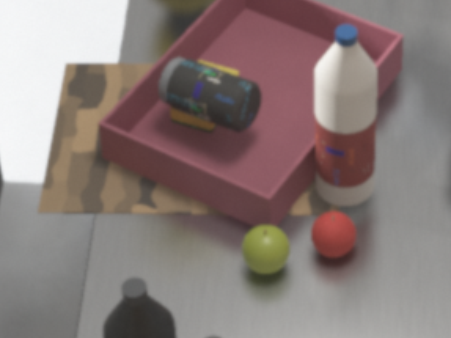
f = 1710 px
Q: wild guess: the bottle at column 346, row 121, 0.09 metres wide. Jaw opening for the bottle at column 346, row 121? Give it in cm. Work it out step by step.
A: Depth ~ 242.6 cm
Opposite edges: (316, 114), (374, 114)
Apparent size = 374 - 316 = 58 px
Real size = depth * apparent size / focal length = 242.6 * 58 / 1710 = 8.2 cm
